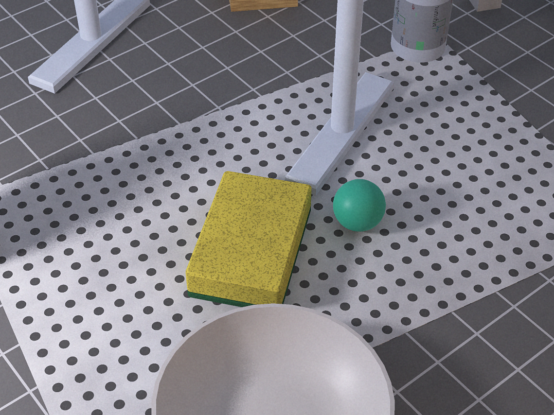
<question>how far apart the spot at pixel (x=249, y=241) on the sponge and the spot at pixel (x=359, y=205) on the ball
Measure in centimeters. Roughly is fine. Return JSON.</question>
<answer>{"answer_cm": 9}</answer>
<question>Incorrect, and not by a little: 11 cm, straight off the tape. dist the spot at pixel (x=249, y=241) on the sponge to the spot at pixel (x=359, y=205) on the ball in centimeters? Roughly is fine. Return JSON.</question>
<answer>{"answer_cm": 11}</answer>
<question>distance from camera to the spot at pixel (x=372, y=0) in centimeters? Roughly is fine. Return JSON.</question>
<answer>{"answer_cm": 124}</answer>
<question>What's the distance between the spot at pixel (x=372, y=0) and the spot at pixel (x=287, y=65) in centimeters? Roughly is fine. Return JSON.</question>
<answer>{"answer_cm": 17}</answer>
